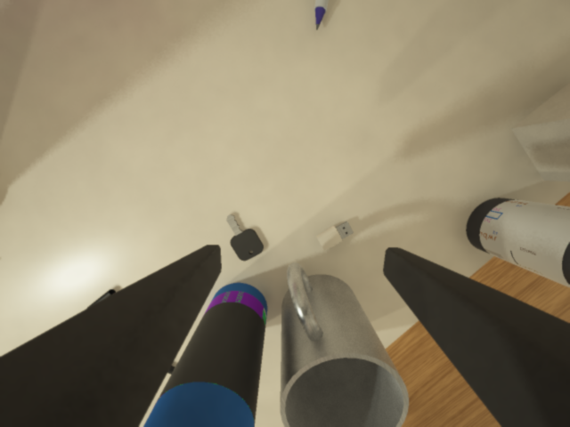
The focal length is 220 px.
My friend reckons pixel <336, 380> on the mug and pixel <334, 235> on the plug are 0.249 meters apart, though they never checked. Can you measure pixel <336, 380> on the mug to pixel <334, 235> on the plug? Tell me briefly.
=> They're about 0.119 meters apart.
